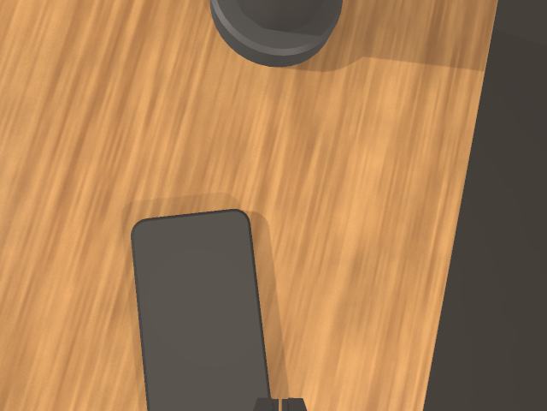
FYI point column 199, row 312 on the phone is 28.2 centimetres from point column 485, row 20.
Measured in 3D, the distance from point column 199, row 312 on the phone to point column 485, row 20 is 28.2 centimetres.
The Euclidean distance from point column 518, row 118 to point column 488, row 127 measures 10.5 centimetres.
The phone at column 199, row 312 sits 21.5 centimetres from the camera.
